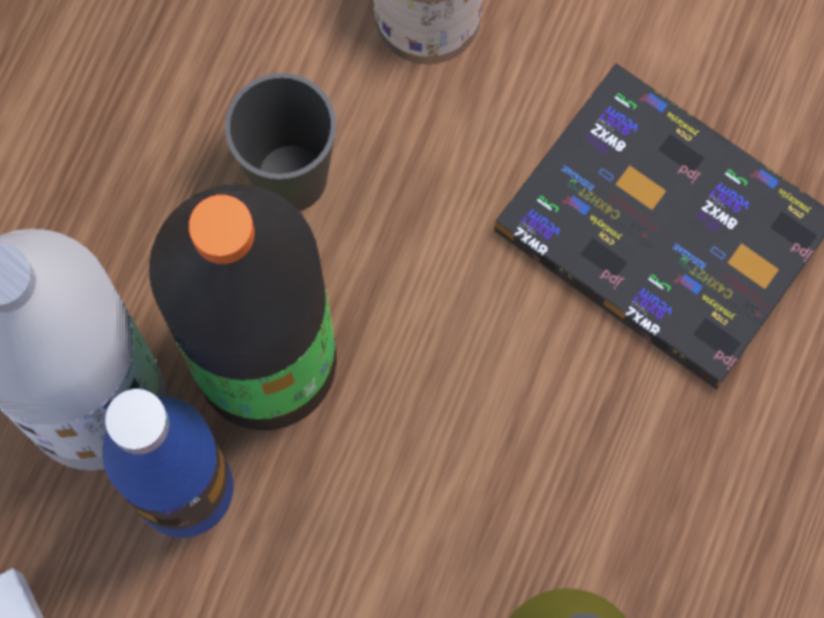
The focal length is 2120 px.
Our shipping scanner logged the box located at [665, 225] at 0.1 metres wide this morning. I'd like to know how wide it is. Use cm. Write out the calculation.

True size ≈ 10.0 cm (given)
There's nothing to calculate: the width is 10.0 cm.
